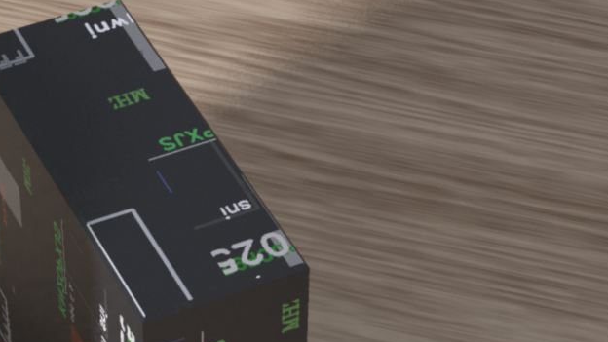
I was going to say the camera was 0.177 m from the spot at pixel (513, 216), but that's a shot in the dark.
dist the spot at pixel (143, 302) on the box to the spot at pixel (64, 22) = 0.069 m.
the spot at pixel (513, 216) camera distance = 0.509 m.
